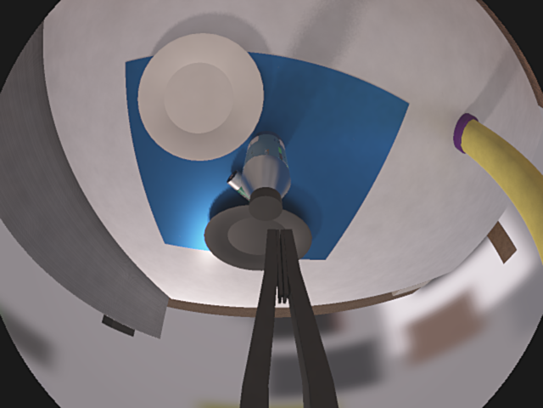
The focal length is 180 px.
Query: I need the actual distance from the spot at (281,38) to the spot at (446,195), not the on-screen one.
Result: About 517 mm, straight-line.
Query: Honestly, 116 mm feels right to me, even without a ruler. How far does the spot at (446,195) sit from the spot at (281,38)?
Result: It comes to 517 mm.
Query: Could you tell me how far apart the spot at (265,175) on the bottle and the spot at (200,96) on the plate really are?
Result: Roughly 151 mm.
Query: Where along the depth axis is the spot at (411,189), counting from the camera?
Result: It's about 316 mm away.
